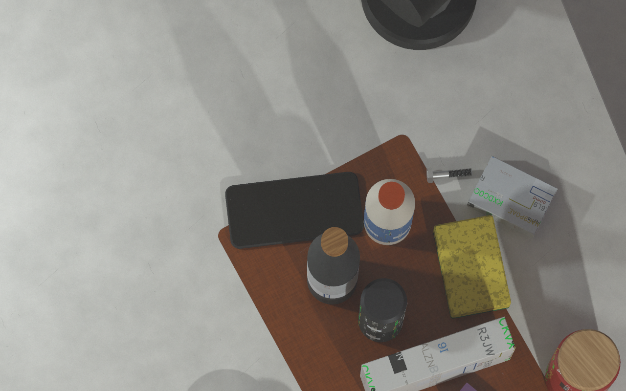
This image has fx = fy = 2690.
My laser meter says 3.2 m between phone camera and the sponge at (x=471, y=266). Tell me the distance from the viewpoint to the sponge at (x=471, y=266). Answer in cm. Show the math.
Depth ~ 320.0 cm (your figure)
Answer: 320.0 cm
